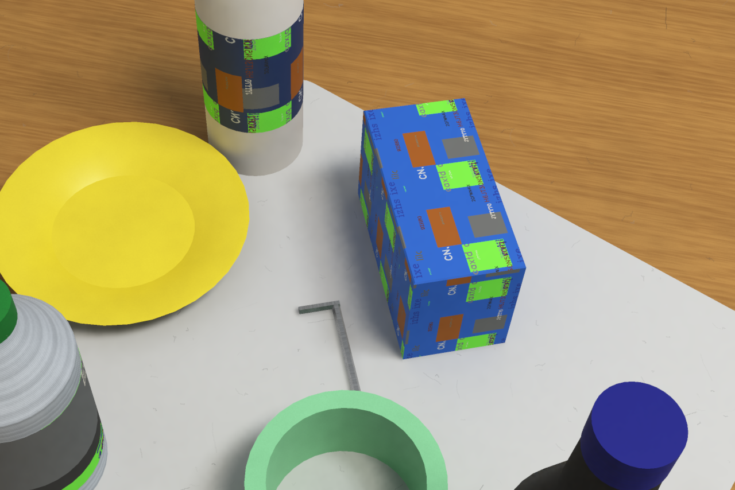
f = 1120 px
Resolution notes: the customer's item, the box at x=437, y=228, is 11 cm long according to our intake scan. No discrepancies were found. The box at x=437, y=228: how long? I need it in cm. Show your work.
Real size = 11.0 cm (as stated)
Answer: 11.0 cm
